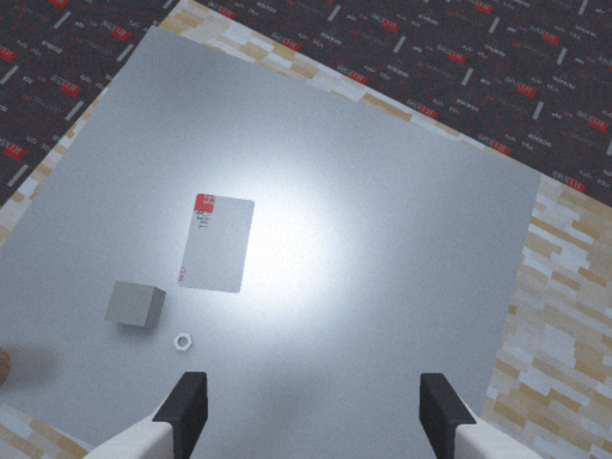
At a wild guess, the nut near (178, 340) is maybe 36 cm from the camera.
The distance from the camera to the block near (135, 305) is 30.3 cm.
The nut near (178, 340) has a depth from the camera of 32.2 cm.
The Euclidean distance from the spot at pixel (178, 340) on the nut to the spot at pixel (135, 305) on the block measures 4.5 cm.
